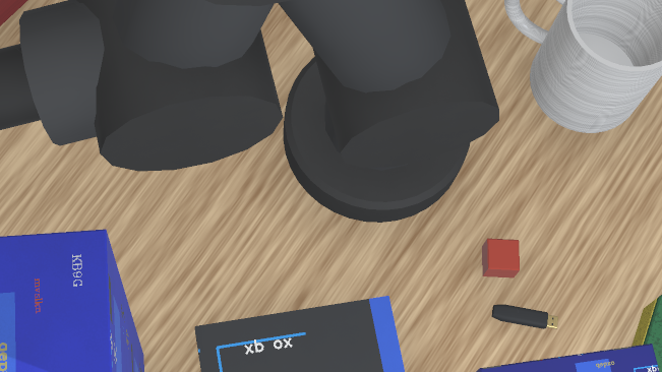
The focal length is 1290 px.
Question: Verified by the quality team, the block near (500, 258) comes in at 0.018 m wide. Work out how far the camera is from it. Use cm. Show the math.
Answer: Real span = 1.8 cm (given)
Opposite edges: (482, 258), (519, 258)
Apparent span = 519 - 482 = 37 px
Distance from the camera = focal length * real span / apparent span = 1290 * 1.8 / 37 = 62.8 cm
